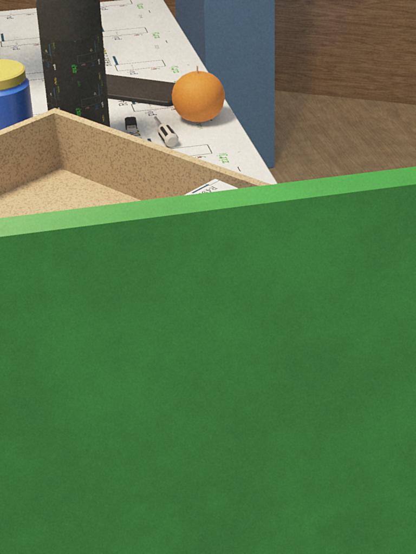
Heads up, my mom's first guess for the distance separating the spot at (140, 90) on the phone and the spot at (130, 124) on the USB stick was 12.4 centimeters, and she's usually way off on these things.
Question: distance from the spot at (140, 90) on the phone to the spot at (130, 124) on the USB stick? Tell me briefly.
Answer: My estimate is 11.8 centimeters.

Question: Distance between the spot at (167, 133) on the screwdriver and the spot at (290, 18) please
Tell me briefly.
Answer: It's about 255.8 centimeters.

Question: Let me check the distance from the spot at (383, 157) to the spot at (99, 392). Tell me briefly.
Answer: ~294.8 centimeters

